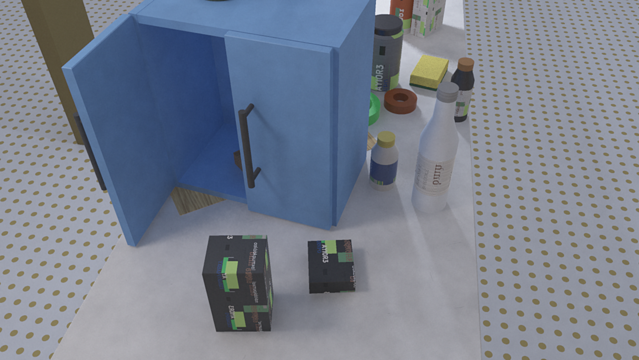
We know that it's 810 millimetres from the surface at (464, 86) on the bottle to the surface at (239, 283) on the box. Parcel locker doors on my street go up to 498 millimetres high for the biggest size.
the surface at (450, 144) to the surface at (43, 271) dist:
2101 millimetres.
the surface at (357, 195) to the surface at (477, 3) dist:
3653 millimetres.
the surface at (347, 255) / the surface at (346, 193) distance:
175 millimetres.
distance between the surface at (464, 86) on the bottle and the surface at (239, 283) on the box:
810 millimetres.
